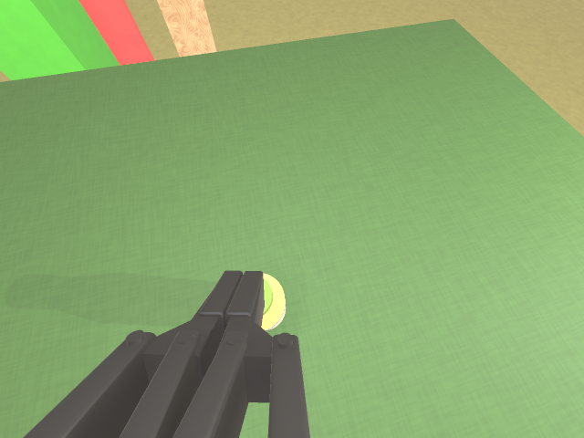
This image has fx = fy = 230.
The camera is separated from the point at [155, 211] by 32 centimetres.
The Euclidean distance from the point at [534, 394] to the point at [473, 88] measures 49 centimetres.
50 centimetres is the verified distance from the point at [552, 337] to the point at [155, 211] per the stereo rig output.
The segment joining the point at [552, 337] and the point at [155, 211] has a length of 50 centimetres.
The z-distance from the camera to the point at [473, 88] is 43 centimetres.
